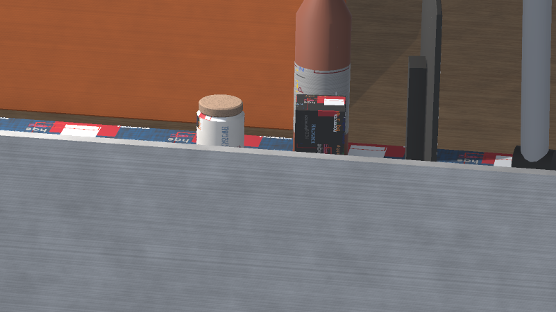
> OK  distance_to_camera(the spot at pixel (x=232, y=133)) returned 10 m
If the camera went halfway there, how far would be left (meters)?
5 m
